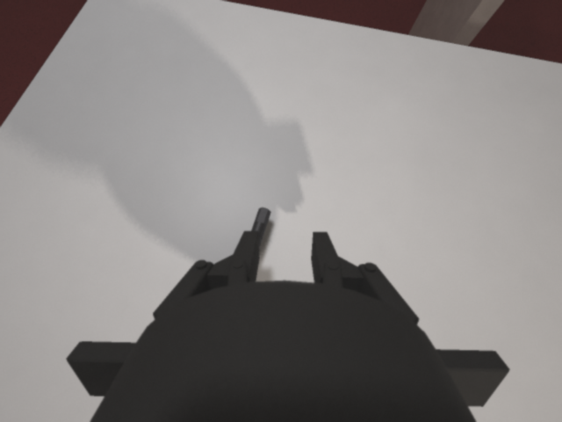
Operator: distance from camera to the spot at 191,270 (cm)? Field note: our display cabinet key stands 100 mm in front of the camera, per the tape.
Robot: It's roughly 9.7 centimetres from the lens.
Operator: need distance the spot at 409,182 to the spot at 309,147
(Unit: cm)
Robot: approx 7.8 centimetres
